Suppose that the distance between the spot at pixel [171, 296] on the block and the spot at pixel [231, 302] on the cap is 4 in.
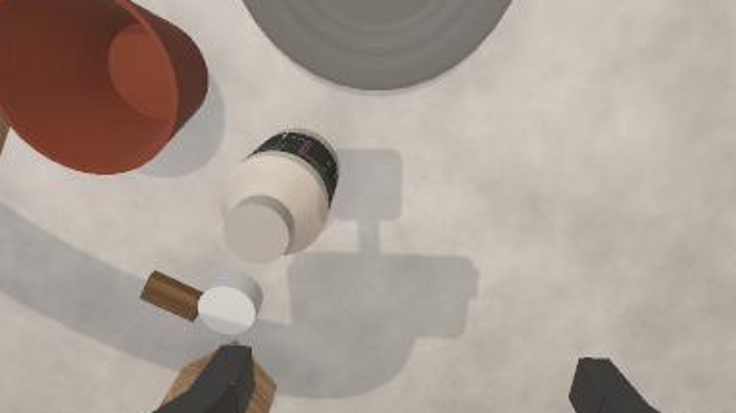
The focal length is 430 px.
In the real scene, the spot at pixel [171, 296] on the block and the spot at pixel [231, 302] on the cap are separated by 4 in, point to point.
